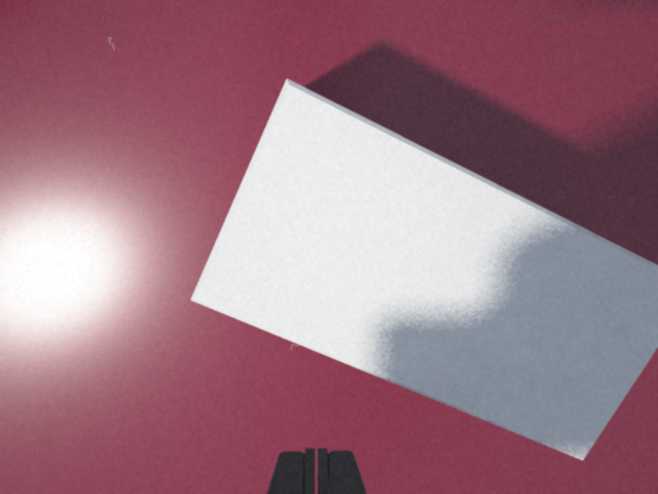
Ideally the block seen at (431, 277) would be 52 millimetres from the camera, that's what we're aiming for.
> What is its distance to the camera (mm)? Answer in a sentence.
Seen from the camera, the block seen at (431, 277) lies at a depth of 107 millimetres.
